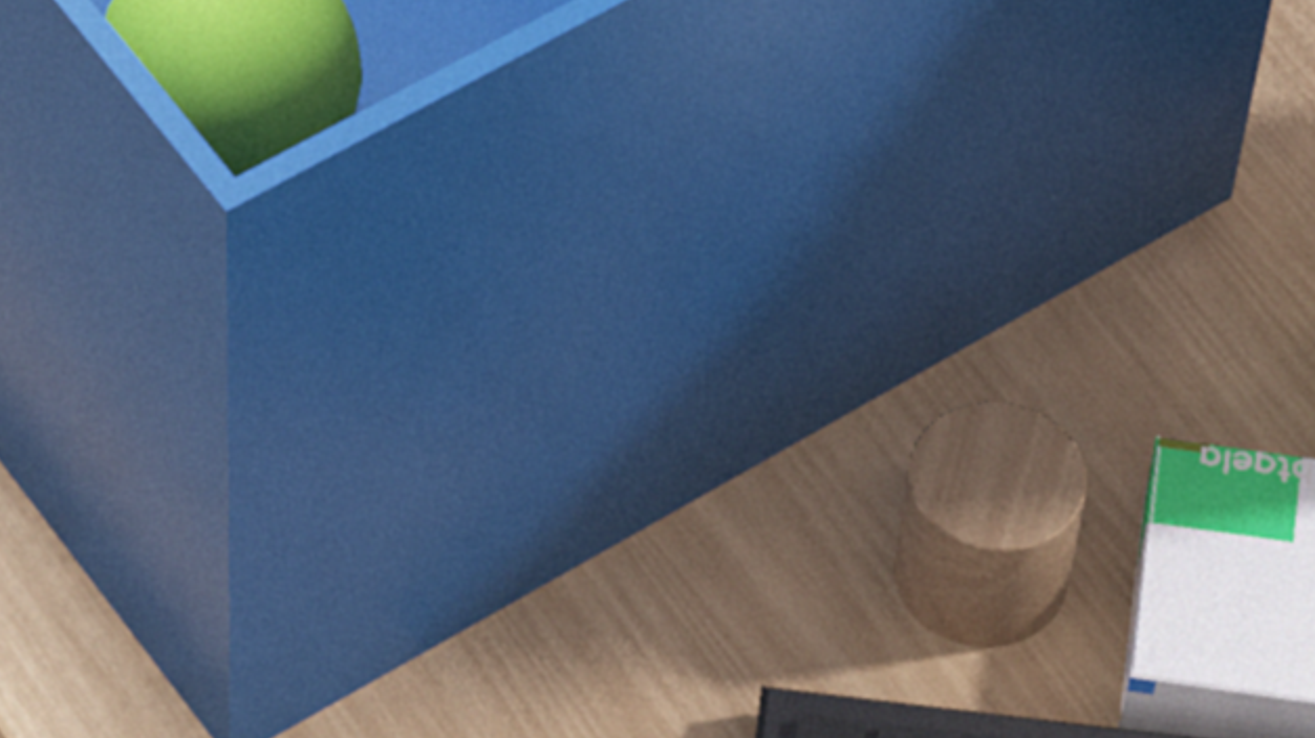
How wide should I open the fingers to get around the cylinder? Maybe 0.04m.
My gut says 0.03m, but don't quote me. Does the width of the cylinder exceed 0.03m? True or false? true
